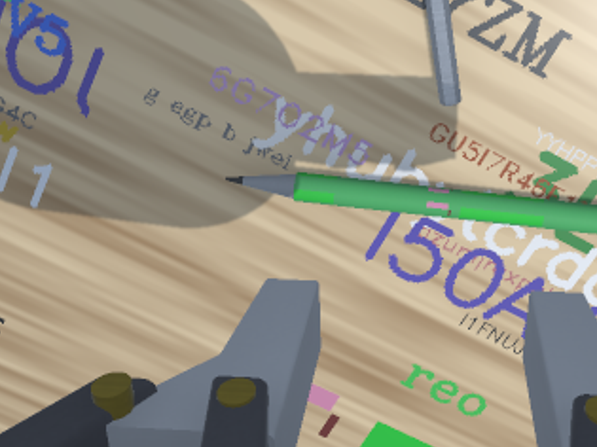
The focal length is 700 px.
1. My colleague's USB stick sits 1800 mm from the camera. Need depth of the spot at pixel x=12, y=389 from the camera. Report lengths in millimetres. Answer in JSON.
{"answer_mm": 230}
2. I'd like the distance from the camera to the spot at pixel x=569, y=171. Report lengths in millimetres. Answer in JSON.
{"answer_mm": 167}
